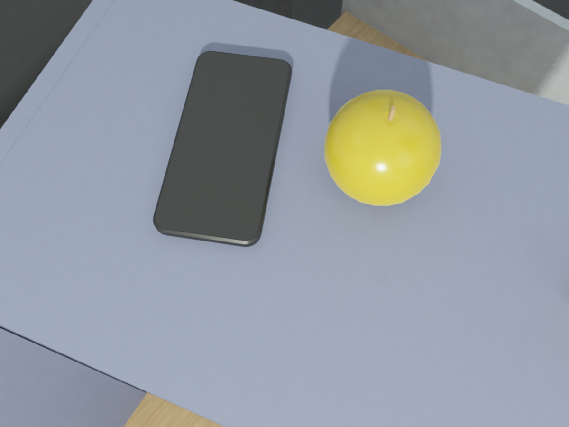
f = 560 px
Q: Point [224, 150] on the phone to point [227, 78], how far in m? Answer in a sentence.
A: Measured point to point, point [224, 150] on the phone and point [227, 78] are 0.06m apart.
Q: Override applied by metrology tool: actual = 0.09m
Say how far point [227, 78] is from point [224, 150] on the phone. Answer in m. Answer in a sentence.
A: Measured in 3D, the distance from point [224, 150] on the phone to point [227, 78] is 0.09m.
